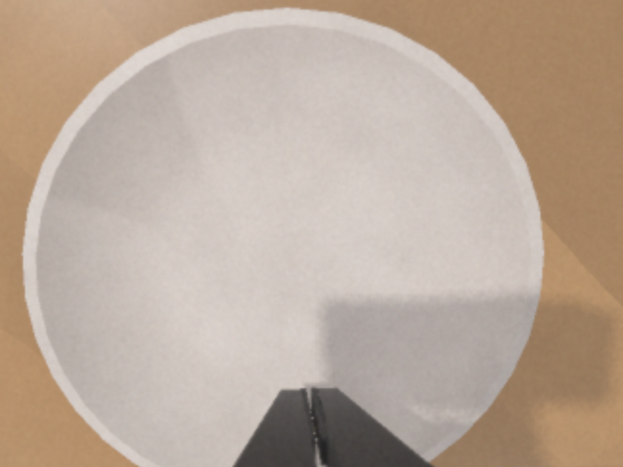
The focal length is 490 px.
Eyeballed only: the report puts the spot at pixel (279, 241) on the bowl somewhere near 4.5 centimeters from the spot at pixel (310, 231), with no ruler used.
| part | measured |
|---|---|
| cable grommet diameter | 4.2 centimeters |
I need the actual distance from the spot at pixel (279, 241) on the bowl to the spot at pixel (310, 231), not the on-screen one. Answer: The Euclidean distance from the spot at pixel (279, 241) on the bowl to the spot at pixel (310, 231) measures 0.9 centimeters.
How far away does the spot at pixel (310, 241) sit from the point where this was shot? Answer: The spot at pixel (310, 241) has a depth from the camera of 13.4 centimeters.
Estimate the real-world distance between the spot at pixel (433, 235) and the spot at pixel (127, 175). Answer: Between the spot at pixel (433, 235) and the spot at pixel (127, 175), the distance is 8.1 centimeters.
